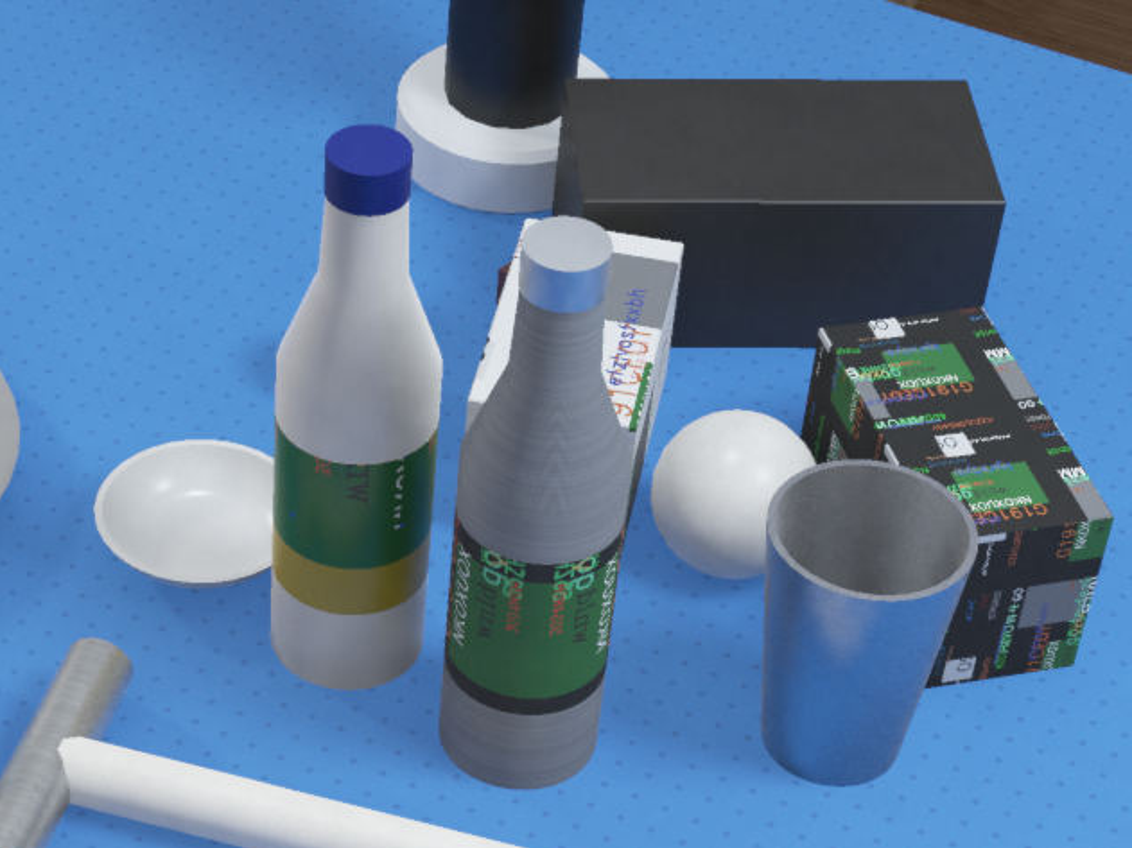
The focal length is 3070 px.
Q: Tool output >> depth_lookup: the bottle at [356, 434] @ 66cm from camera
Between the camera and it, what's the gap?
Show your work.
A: Depth = 66.0 cm, as given
No estimate is needed, so the answer is 66.0 cm.
